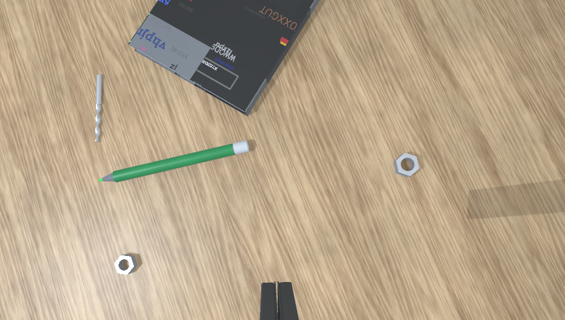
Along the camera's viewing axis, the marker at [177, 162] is 34 centimeters out.
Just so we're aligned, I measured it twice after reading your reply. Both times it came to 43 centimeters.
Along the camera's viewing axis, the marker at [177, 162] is 43 centimeters out.
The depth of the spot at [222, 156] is 43 centimeters.
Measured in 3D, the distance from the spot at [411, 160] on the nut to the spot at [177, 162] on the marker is 27 centimeters.
